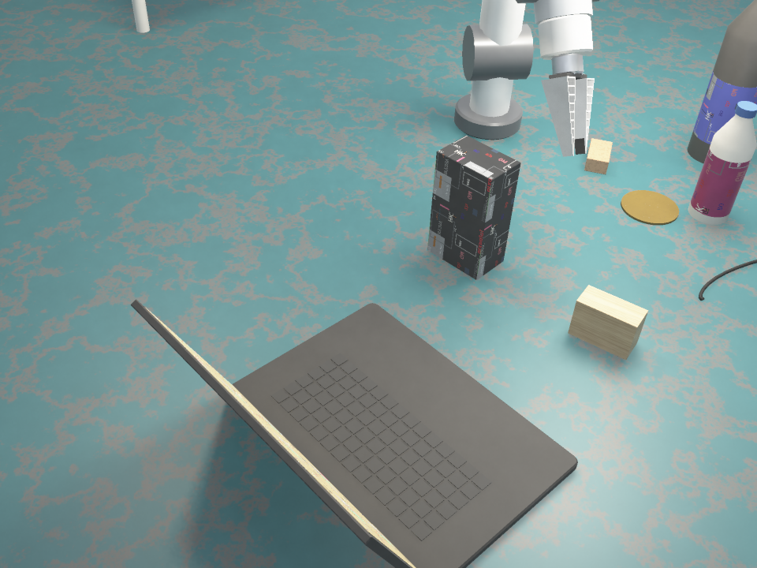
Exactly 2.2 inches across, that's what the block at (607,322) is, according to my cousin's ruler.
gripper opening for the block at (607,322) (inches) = 2.2
